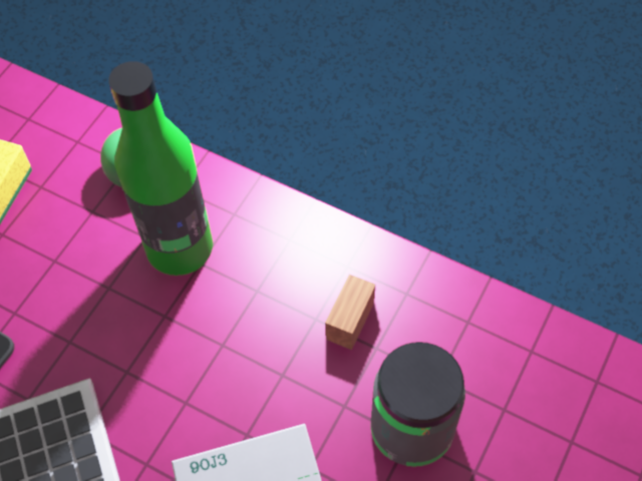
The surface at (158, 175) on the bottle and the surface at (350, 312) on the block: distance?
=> 19.3 cm
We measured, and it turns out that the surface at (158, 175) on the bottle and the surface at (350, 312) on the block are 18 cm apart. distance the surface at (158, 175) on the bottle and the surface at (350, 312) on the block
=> 18 cm
